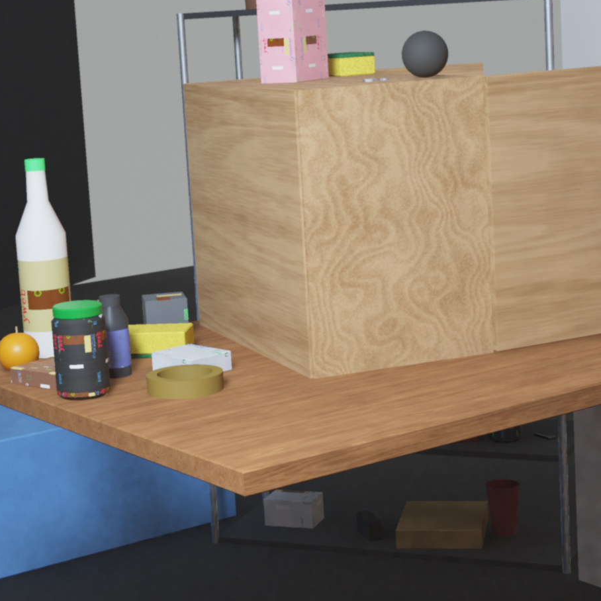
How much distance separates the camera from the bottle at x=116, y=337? 231cm
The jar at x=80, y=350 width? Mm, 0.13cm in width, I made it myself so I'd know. Roughly 7cm. The 0.13cm figure must have the wrong number or unit.
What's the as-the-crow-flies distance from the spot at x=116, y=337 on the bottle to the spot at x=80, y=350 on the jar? 14cm
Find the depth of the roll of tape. 217cm
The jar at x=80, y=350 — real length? 14cm
